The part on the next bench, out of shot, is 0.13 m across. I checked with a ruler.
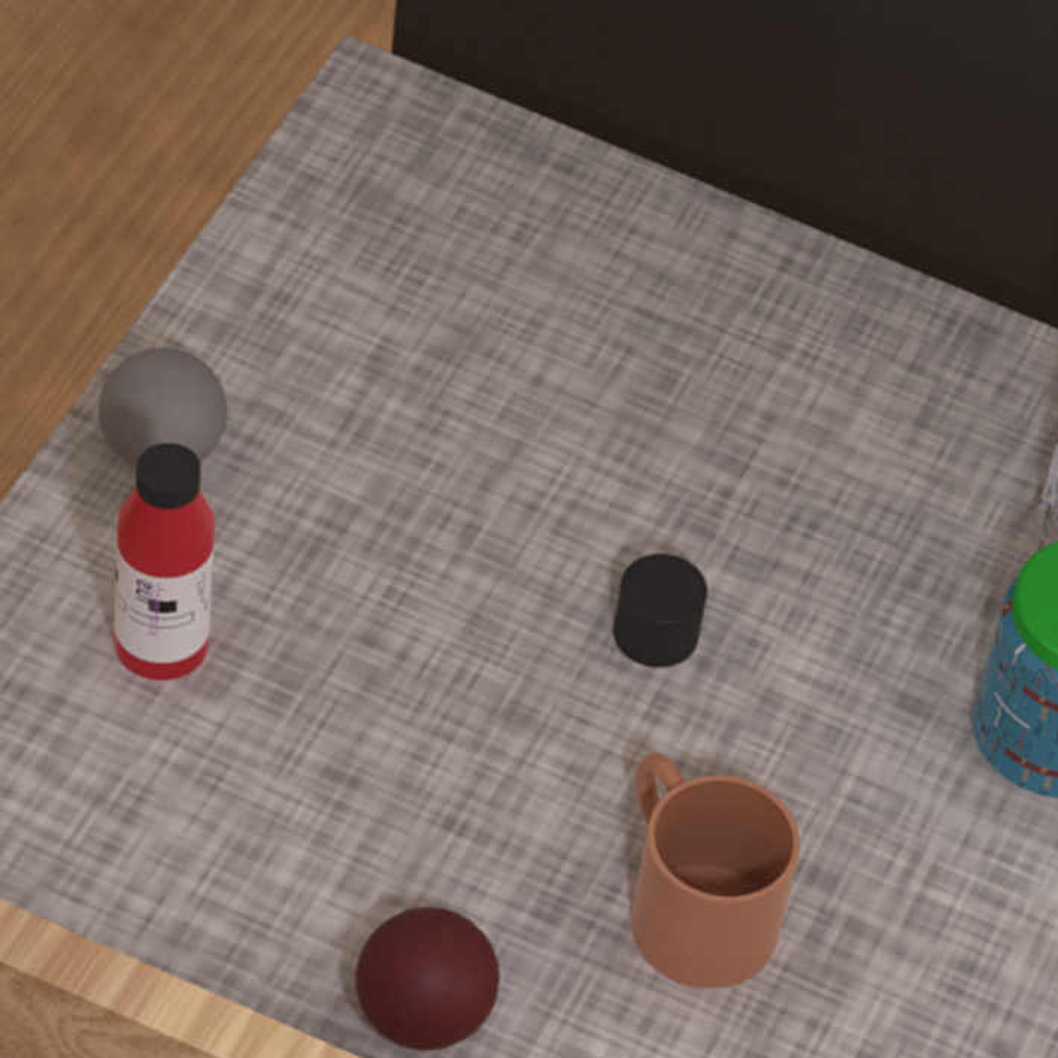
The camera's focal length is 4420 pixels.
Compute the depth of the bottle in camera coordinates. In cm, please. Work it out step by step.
Actual size ≈ 4.5 cm
Edges: (116, 560), (213, 563)
Size in the image = √((213 − 116)² + (563 − 560)²) = 97 px
Distance = focal length × actual size / size in the image = 4420 × 4.5 / 97 = 205.1 cm
